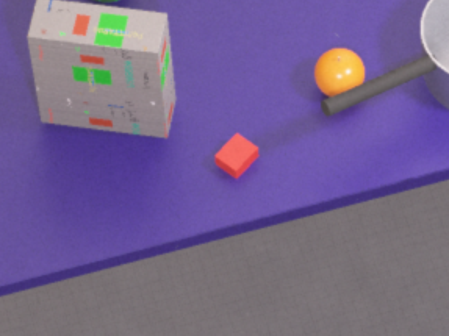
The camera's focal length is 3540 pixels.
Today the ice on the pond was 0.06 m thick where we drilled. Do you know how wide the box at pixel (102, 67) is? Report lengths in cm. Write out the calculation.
Depth ≈ 459.7 cm
Edge pixels: (32, 59), (172, 76)
Size in pixels = √((172 − 32)² + (76 − 59)²) = 141 px
Real size = depth × size in pixels ÷ focal length = 459.7 × 141 ÷ 3540 = 18.3 cm
